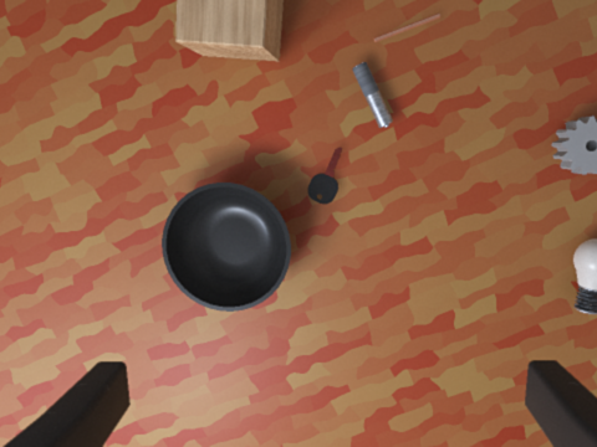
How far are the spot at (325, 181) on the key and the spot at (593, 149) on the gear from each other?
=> 7 in
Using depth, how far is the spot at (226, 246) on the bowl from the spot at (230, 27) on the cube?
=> 6 in
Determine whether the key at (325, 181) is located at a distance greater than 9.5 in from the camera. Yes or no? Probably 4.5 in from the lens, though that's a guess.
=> yes
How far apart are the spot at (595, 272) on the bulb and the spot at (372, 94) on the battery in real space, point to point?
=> 7.3 in
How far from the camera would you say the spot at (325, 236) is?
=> 14.8 in
